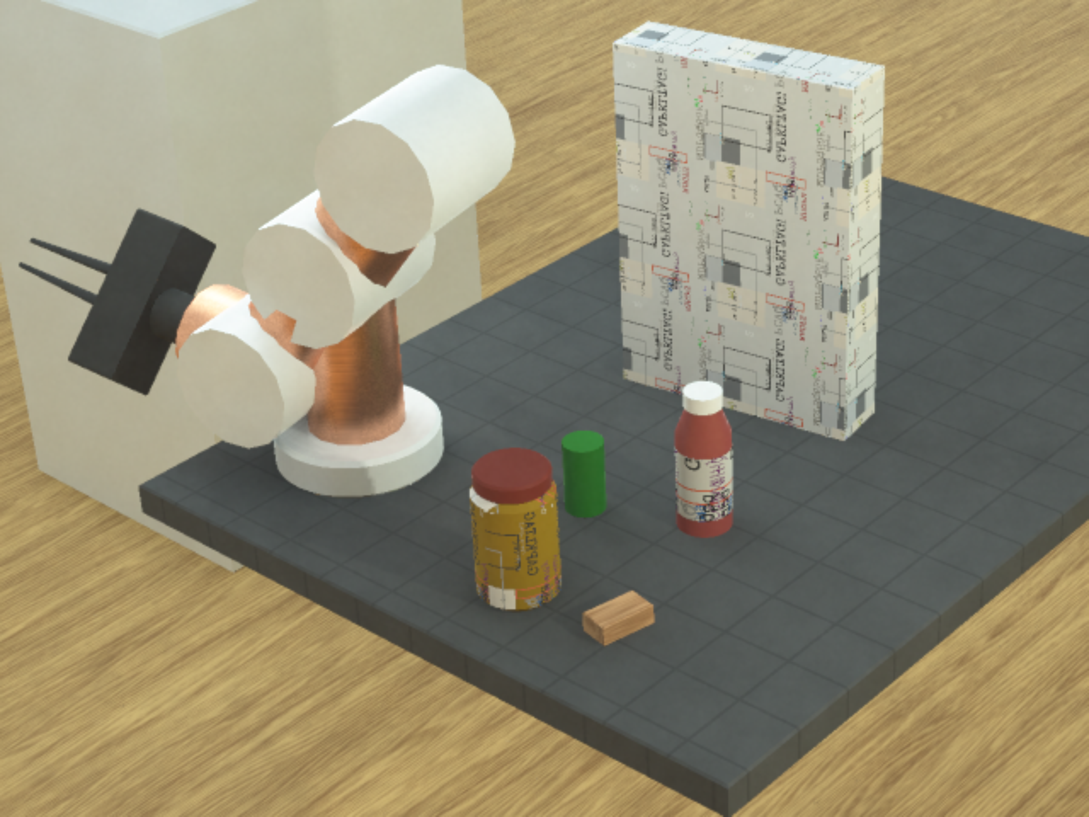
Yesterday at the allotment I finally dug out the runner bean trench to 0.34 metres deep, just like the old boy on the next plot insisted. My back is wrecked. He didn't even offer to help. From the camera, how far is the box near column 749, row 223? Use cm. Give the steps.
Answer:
Actual span ~ 32.0 cm
Opposite edges: (738, 411), (749, 42)
Apparent span = sqrt((749 - 738)**2 + (411 - 42)**2) = 369 px
Focal length ~ 2260 px
Distance from the camera = focal length * actual span / apparent span = 2260 * 32.0 / 369 = 196.0 cm
